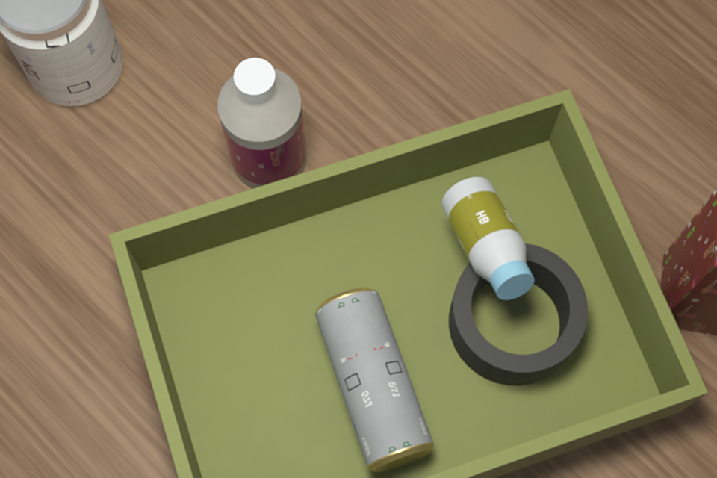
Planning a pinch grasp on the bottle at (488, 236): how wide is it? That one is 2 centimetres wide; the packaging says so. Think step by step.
True size = 2.0 cm (from the question)
There's nothing to calculate: the width is 2.0 cm.
